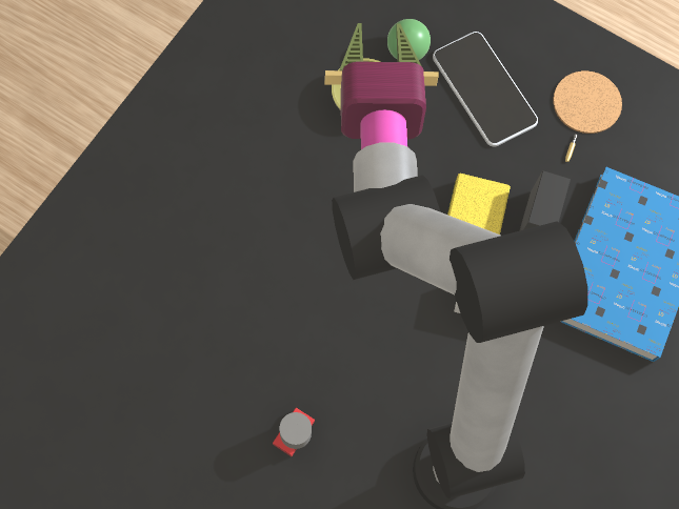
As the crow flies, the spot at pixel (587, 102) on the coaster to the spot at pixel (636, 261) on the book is 9 inches.
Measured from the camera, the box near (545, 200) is 51.6 inches away.
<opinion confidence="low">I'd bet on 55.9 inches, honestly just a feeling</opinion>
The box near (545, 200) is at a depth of 51.6 inches.
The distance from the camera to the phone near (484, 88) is 56 inches.
